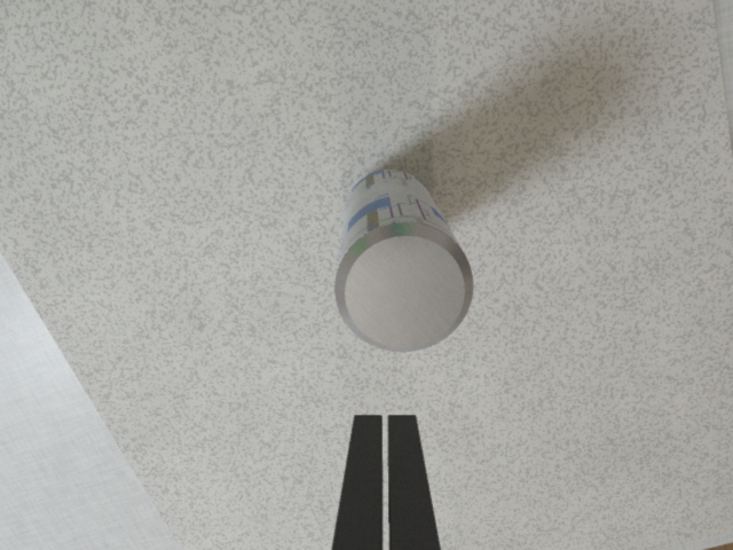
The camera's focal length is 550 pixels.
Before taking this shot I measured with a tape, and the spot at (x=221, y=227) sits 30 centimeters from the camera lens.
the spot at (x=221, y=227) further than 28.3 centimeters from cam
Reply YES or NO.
YES
